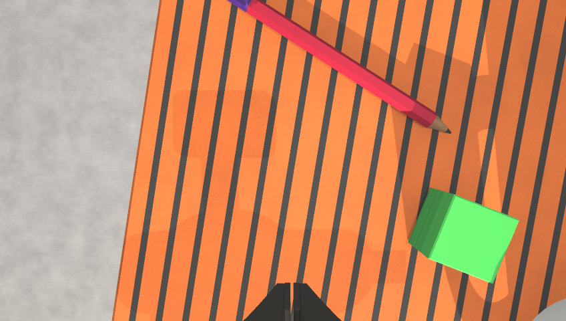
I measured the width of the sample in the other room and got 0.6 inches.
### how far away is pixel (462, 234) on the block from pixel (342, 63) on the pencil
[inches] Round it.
approximately 4 inches

